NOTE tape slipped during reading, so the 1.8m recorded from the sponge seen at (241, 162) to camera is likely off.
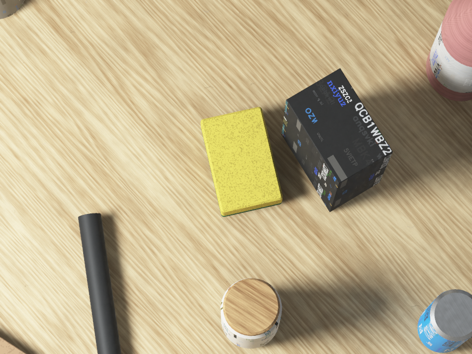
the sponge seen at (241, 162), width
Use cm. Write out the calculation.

Depth: about 196.2 cm
Edge pixels: (210, 168), (272, 154)
Apparent span = sqrt((272 - 210)^2 + (168 - 154)^2) = 64 px
Focal length: about 1820 px
Physical span = depth * apparent span / focal length = 196.2 * 64 / 1820 = 6.9 cm
